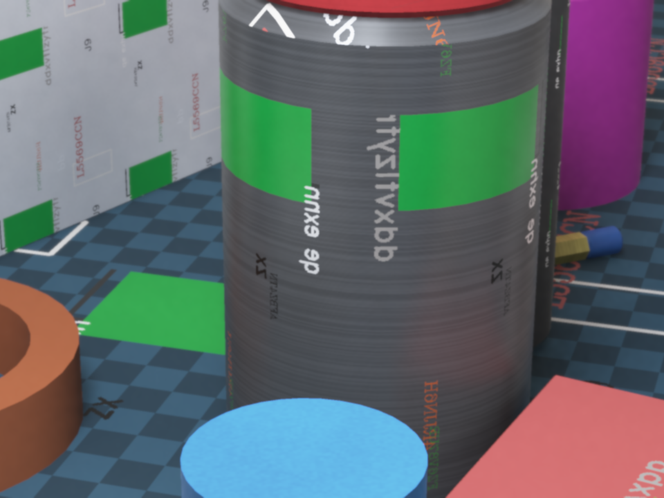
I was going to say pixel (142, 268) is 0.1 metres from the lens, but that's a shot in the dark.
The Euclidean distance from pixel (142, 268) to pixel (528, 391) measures 0.184 metres.
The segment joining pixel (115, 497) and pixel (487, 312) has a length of 0.114 metres.
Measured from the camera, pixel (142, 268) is 0.621 metres away.
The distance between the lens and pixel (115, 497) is 0.484 metres.
